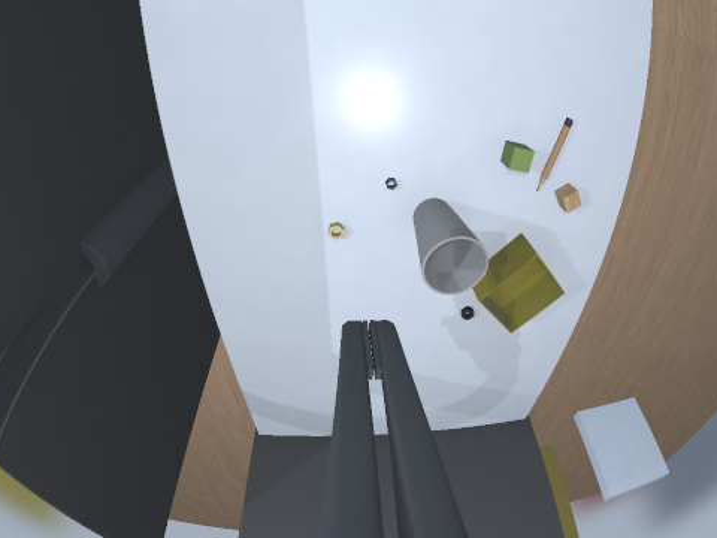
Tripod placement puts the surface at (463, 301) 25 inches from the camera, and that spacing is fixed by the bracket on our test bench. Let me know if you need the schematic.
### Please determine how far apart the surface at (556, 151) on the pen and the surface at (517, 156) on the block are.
about 3.1 inches

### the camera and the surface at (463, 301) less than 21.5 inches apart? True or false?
false

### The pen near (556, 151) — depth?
about 18.4 inches

